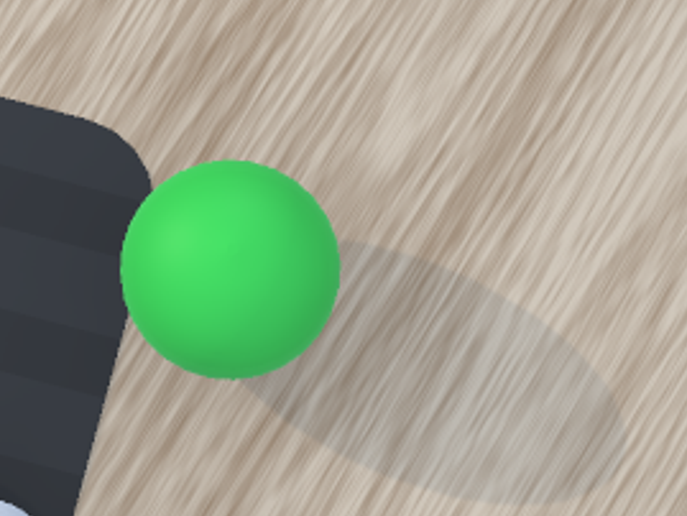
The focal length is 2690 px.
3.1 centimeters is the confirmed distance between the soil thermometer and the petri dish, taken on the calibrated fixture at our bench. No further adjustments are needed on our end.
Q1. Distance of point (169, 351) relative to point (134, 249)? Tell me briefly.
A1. Looks like 1.9 centimeters.

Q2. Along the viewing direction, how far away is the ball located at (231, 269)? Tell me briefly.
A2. Looks like 46.7 centimeters.

